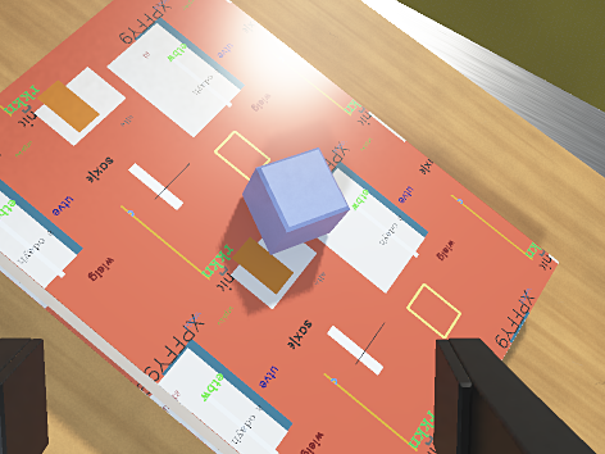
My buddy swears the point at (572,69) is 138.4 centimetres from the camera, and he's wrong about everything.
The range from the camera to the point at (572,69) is 166.4 centimetres.
